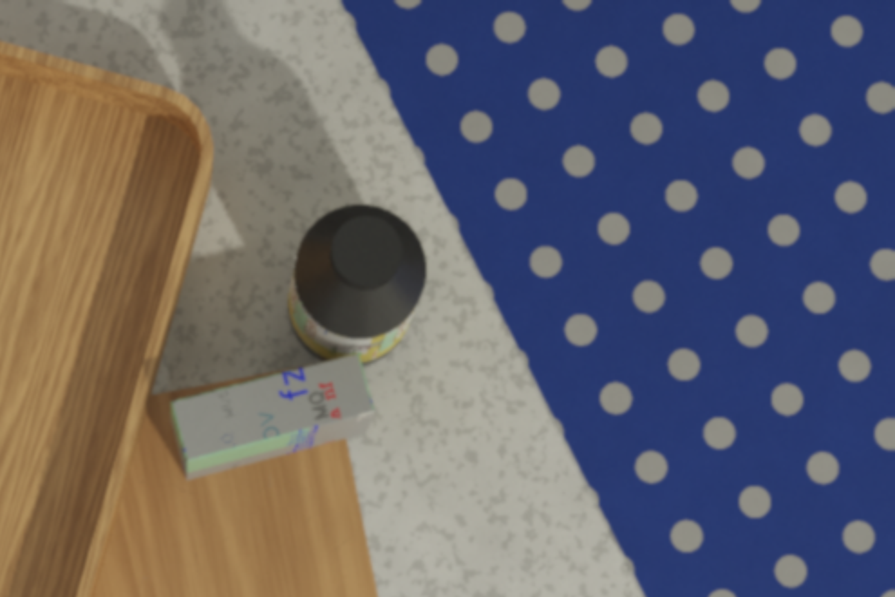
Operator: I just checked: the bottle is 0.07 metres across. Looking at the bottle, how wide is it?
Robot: You said it's 0.07 metres.
